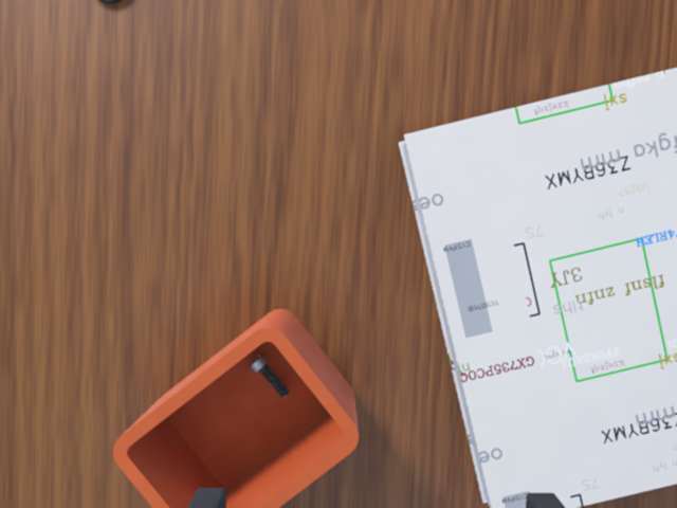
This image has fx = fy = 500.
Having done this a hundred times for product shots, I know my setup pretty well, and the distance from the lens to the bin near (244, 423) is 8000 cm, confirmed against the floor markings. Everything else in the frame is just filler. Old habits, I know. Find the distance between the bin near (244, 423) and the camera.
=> That 8000 cm doesn't fit this picture. I'd estimate 26.6 cm.
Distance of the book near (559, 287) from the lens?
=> about 24.3 cm
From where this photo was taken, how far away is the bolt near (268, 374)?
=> about 25.6 cm
